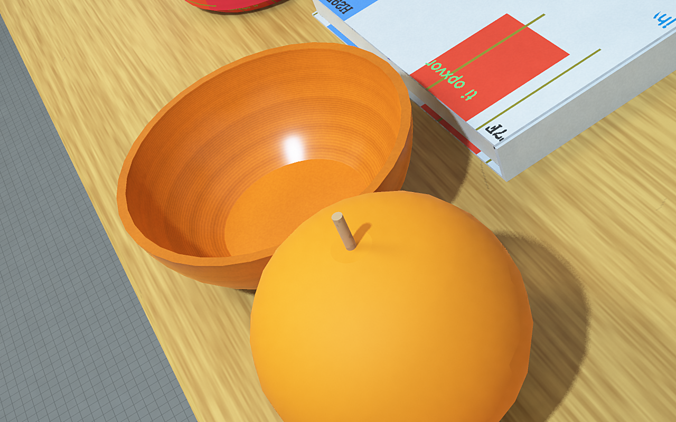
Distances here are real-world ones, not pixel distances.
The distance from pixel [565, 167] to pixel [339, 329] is 12.1 cm.
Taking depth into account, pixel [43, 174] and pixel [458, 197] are 179.2 cm apart.
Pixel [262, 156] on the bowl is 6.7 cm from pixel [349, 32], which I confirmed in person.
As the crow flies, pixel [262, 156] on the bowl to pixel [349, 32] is 6.7 cm.
